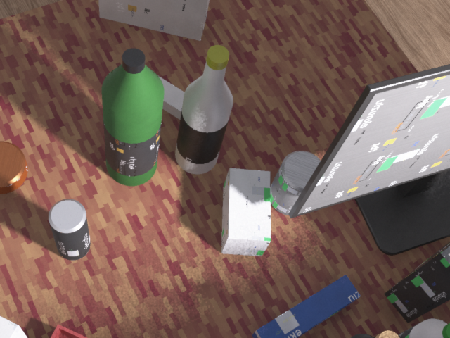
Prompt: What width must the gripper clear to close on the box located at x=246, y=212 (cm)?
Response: 7.9cm

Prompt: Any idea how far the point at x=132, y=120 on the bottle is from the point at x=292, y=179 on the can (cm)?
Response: 28cm

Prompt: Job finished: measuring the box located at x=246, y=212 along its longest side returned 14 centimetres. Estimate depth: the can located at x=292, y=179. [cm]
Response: 101.5cm

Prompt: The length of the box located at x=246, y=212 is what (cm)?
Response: 14cm

